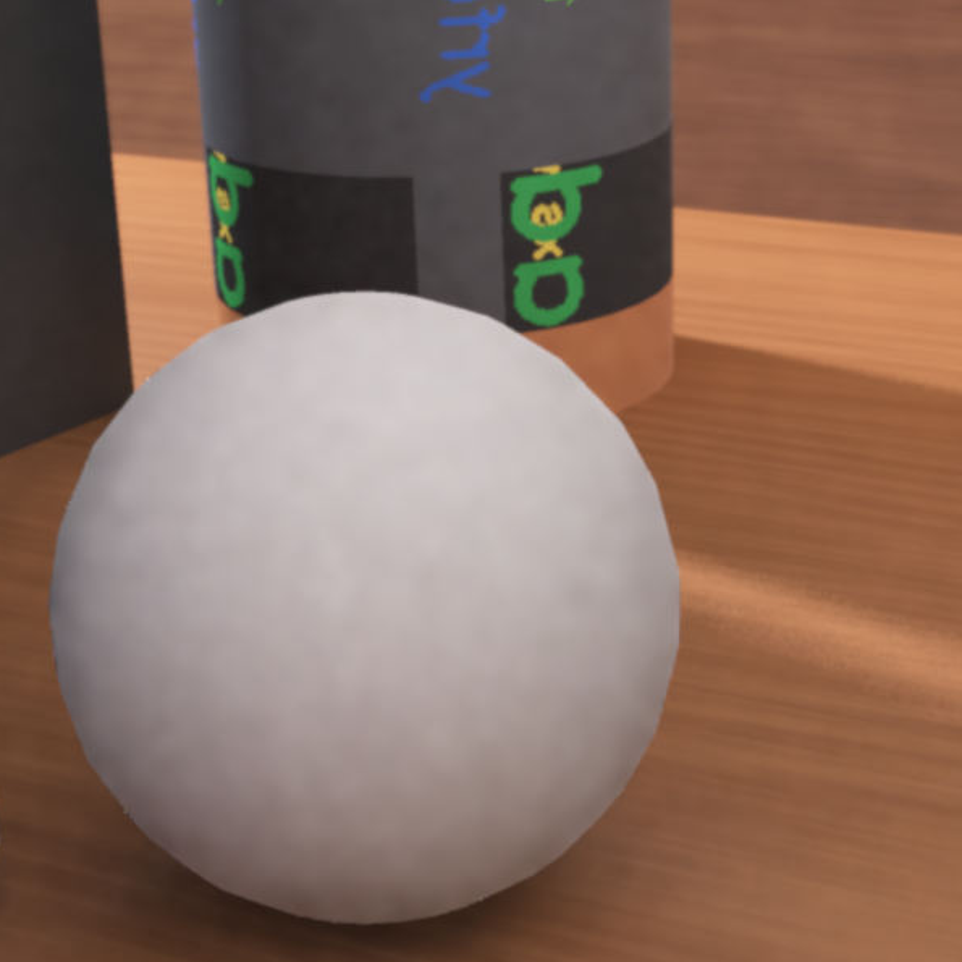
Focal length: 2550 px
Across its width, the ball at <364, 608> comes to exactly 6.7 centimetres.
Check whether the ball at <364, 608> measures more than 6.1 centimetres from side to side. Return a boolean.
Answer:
True
